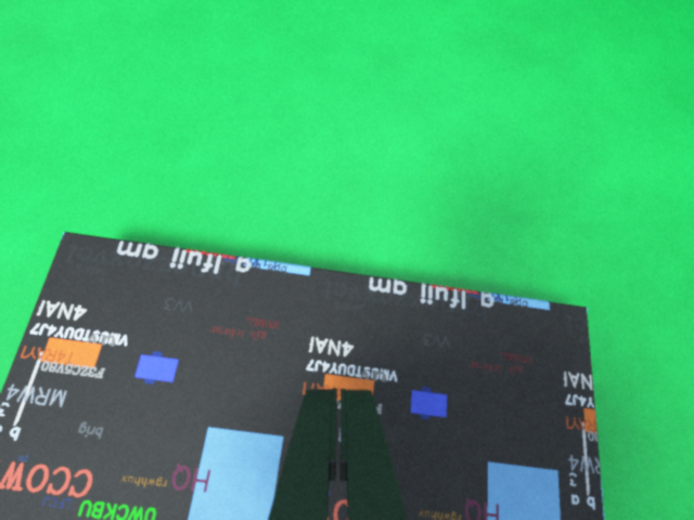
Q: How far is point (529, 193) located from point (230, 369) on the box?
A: approx 15.2 centimeters
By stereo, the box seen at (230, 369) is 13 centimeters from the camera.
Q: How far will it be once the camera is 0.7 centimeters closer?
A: It works out to 12.3 centimeters.
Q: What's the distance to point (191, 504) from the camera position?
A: That's 11.7 centimeters.
